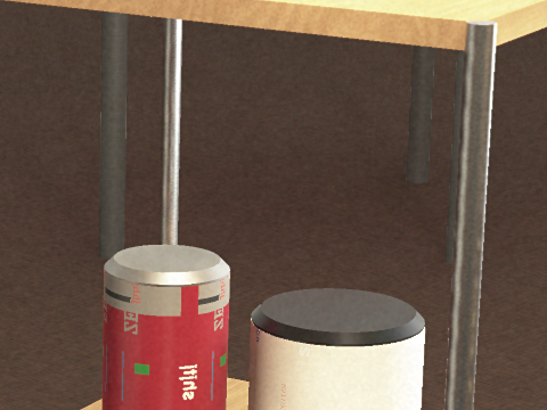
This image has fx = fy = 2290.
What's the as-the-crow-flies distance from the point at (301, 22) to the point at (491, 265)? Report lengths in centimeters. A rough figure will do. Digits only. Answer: 174
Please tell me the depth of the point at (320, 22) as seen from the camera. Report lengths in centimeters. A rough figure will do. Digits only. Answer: 80
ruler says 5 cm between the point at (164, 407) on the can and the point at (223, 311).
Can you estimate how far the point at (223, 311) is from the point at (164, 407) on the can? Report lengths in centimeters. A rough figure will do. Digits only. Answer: 5
